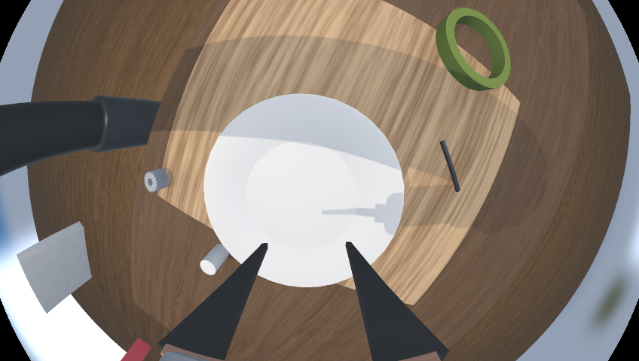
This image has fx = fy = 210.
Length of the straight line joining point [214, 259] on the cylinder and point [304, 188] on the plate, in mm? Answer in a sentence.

A straight line from point [214, 259] on the cylinder to point [304, 188] on the plate would be 127 millimetres long.

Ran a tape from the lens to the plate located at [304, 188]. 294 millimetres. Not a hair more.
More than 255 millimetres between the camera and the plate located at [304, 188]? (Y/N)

Y

